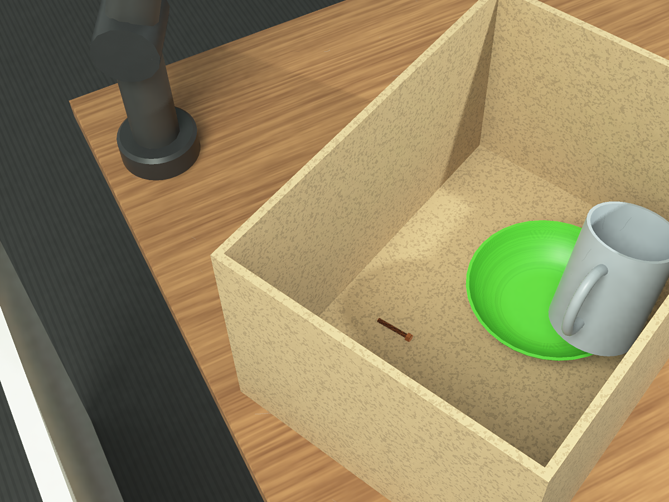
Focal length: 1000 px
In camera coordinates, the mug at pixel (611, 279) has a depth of 83 cm.
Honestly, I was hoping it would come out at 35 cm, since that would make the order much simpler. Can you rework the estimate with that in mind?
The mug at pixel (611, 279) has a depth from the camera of 83 cm.
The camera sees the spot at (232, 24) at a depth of 232 cm.
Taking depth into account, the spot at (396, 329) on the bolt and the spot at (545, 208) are 22 cm apart.
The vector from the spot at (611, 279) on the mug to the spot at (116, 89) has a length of 64 cm.
